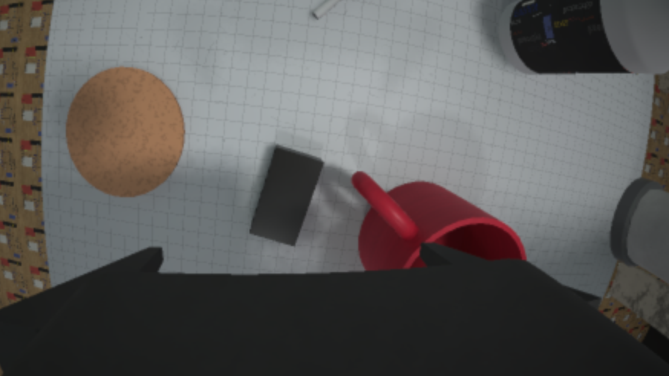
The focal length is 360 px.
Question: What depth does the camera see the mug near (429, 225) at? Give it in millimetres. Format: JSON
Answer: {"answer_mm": 178}

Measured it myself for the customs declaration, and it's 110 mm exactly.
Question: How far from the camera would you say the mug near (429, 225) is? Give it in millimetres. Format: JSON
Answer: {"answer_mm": 110}

